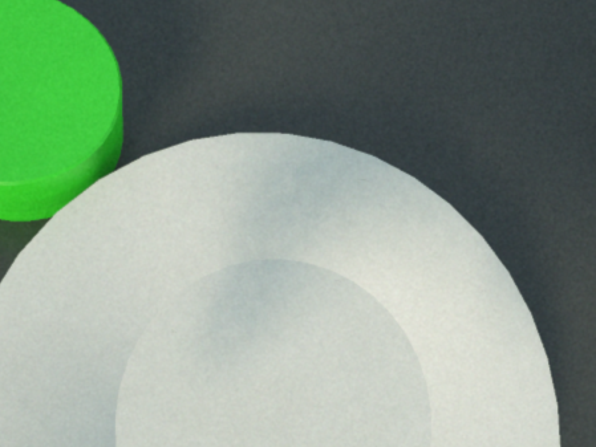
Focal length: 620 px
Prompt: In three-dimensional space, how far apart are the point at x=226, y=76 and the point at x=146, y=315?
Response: 3.1 in

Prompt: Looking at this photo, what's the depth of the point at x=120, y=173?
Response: 6.4 in

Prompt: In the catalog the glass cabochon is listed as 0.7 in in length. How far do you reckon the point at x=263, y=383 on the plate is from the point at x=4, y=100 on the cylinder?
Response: 3.7 in

